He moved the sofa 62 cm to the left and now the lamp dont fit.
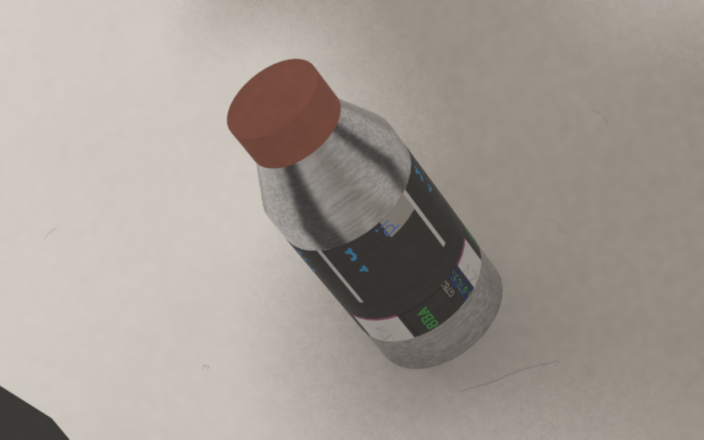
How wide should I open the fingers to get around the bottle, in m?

0.044 m

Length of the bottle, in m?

0.108 m

